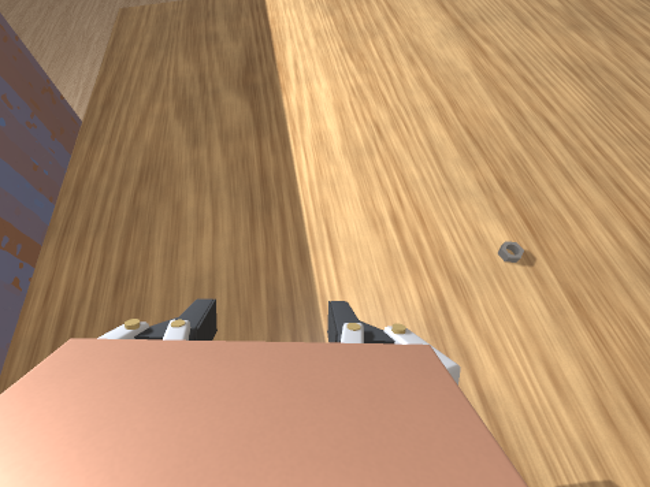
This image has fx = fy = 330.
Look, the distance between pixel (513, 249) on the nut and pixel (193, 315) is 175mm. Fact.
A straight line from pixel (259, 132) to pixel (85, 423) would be 234mm long.
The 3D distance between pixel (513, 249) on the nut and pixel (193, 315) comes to 175mm.
